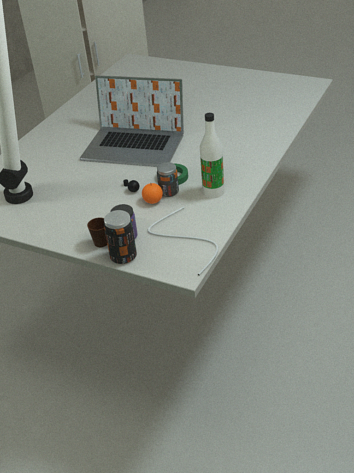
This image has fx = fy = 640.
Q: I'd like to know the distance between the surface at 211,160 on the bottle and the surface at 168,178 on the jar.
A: approximately 0.17m
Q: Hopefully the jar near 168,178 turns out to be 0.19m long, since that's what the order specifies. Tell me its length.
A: approximately 0.12m
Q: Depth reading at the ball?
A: approximately 2.25m
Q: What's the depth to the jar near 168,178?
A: approximately 2.18m
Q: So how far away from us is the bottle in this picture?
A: approximately 2.11m
